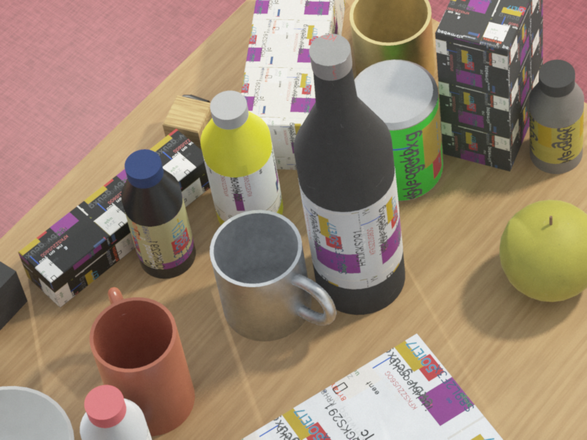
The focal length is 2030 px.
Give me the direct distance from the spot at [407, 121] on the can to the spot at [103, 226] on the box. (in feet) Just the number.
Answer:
0.9
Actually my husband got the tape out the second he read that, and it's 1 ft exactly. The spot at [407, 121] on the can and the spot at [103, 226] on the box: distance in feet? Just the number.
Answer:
1
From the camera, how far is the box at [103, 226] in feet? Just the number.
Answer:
6.3
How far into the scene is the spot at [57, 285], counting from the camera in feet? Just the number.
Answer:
6.2
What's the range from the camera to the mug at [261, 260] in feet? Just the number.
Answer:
6.3
